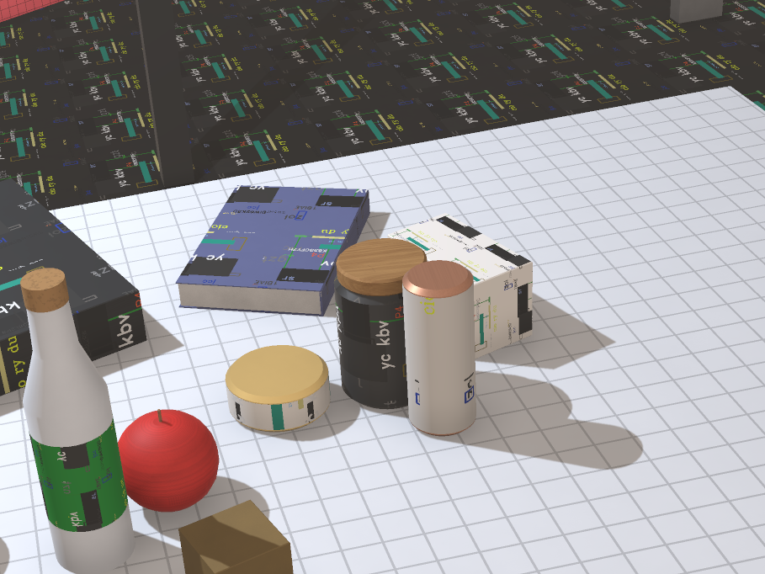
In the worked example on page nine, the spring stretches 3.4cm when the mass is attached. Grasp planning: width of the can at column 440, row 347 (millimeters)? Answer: 51 millimeters.
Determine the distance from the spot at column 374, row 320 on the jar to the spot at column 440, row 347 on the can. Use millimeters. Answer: 63 millimeters.
